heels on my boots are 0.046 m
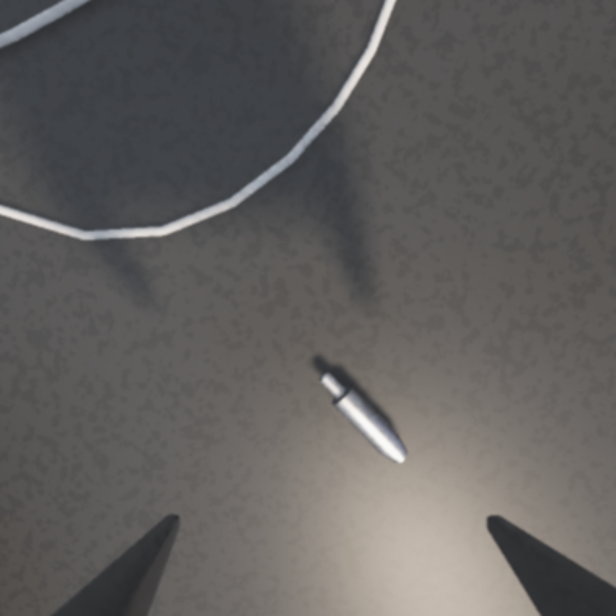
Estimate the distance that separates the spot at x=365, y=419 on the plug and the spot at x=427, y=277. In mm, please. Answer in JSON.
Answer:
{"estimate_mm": 61}
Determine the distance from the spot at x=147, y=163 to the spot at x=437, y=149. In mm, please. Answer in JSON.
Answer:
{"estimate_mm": 111}
